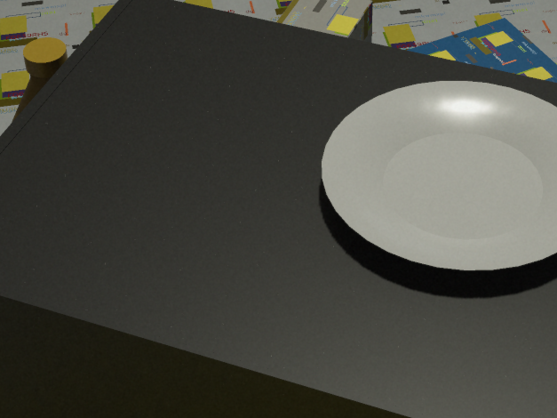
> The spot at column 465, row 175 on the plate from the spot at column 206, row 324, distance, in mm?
about 185 millimetres
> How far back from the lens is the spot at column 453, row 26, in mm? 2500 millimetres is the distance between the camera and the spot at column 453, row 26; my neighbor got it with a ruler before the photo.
2500 millimetres
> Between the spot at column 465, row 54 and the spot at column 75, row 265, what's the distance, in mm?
about 487 millimetres
